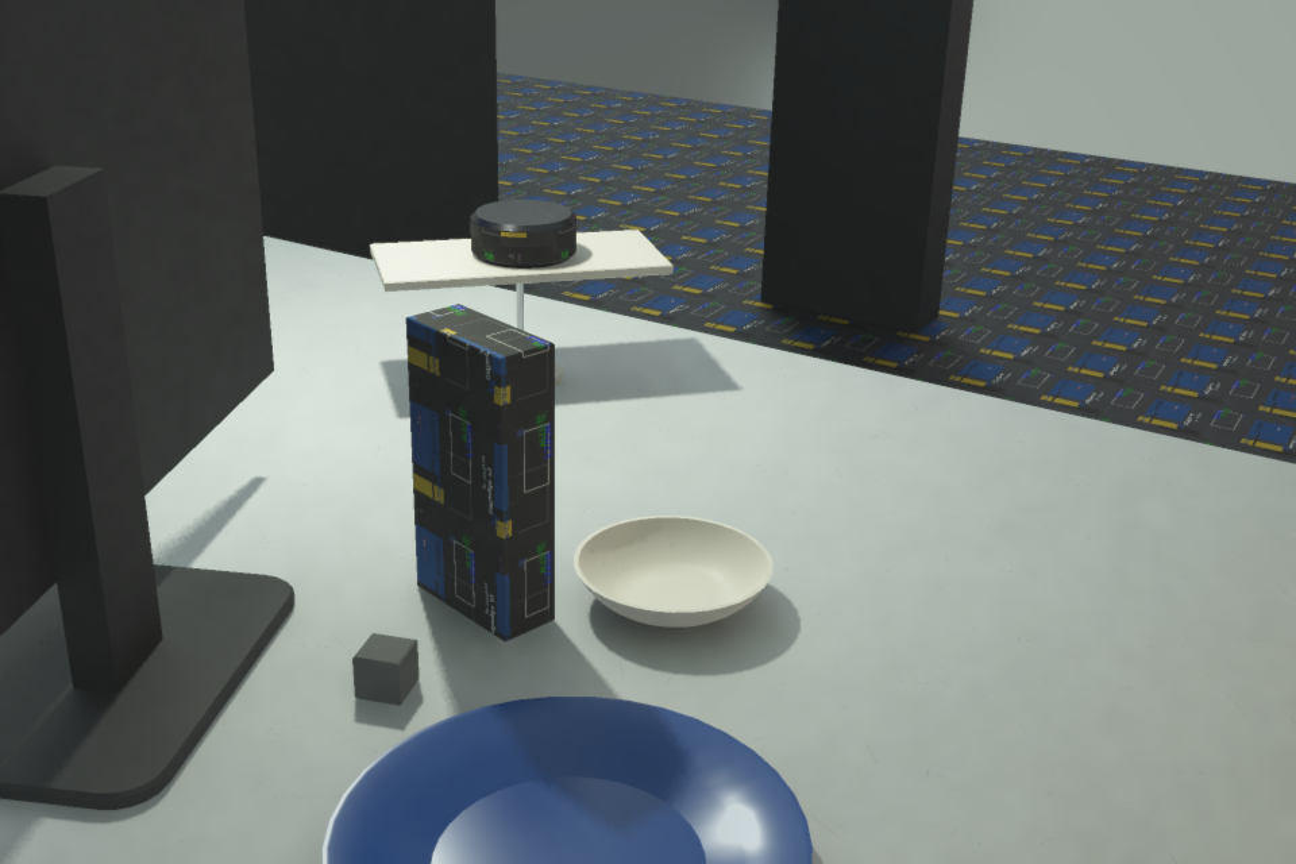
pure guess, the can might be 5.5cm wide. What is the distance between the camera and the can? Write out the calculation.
Actual size ≈ 8.2 cm
Edge pixels: (471, 234), (575, 234)
Size in the image = 575 - 471 = 104 px
Focal length ≈ 1460 px
Depth = focal length × actual size / size in the image = 1460 × 8.2 / 104 = 115.1 cm
